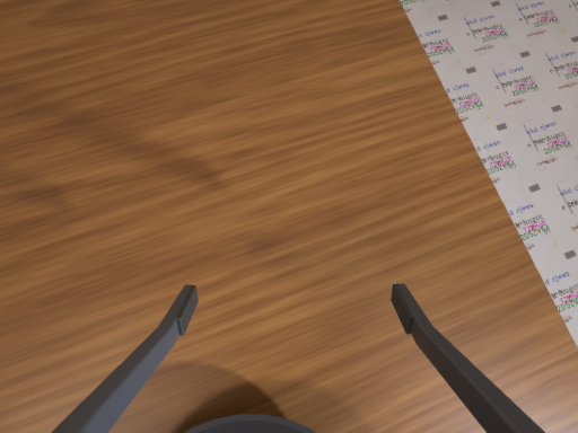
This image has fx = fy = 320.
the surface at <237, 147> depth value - 22 cm
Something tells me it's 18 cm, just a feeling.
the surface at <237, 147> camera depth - 22 cm
